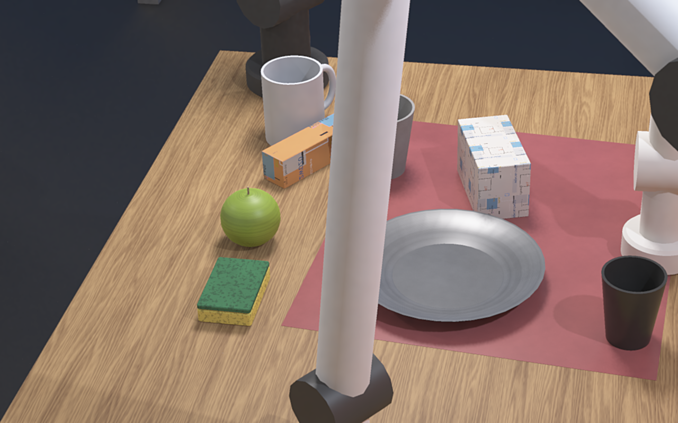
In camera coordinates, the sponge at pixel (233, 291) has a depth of 1.6 m.
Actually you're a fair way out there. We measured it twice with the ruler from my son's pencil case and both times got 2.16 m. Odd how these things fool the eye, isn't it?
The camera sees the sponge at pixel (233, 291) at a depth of 2.16 m.
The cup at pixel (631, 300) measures 0.08 m across.
